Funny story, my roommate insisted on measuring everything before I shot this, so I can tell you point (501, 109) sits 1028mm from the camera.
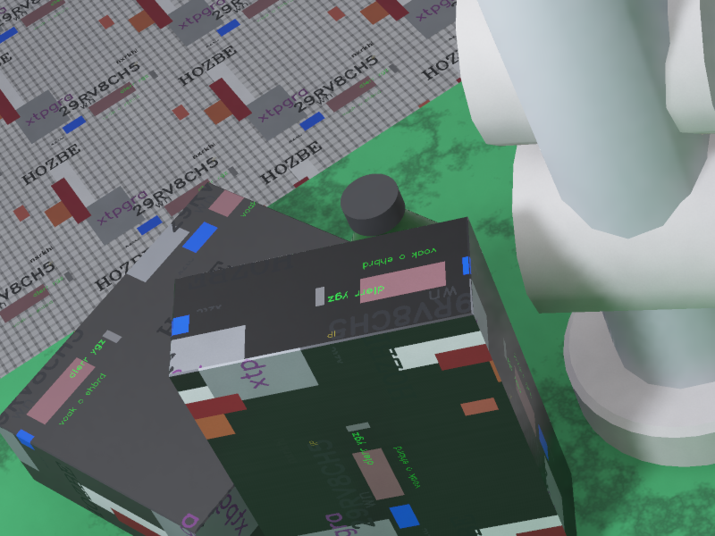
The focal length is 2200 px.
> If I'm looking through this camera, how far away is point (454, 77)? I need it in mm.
2671mm
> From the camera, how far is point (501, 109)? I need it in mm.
1028mm
